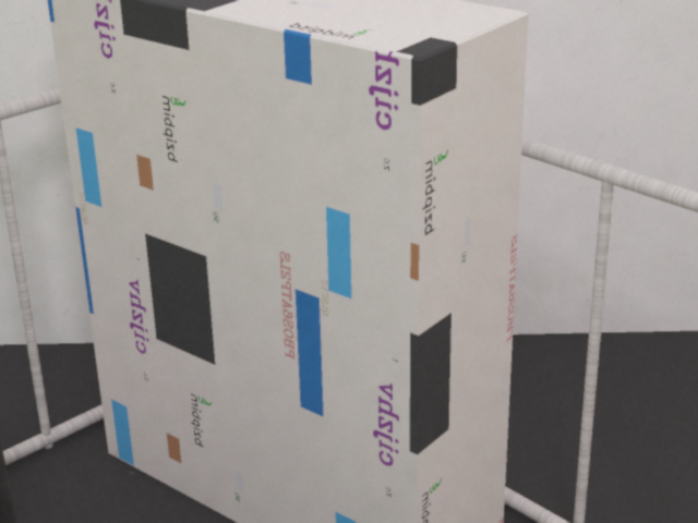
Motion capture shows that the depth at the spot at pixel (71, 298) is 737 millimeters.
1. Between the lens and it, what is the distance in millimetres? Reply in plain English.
The depth is 737 millimeters.
